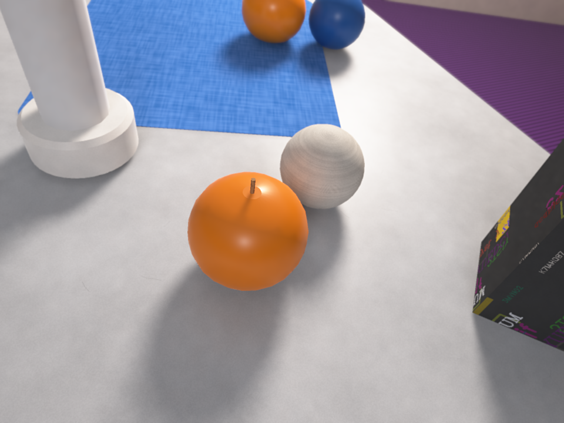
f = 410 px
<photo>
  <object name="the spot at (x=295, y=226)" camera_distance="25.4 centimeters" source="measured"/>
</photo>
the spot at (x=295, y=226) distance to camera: 25.4 centimeters
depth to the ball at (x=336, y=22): 50 centimeters
